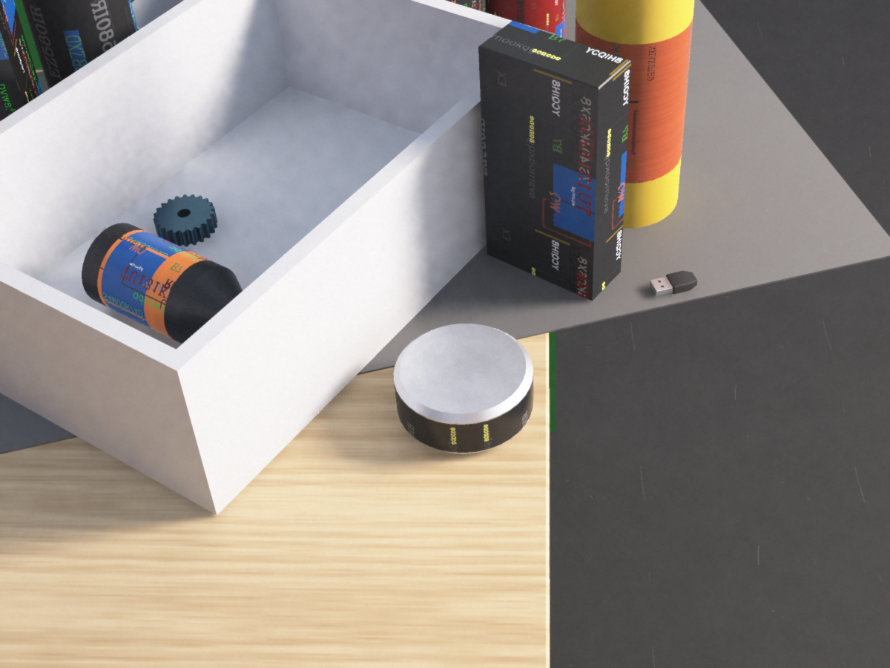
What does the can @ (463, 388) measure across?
approximately 8.3 centimetres
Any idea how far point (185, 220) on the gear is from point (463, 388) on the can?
approximately 27.8 centimetres
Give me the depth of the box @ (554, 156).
approximately 83 centimetres
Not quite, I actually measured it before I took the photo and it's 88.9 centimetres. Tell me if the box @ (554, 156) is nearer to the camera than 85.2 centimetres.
no
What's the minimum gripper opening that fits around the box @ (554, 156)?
approximately 10.1 centimetres
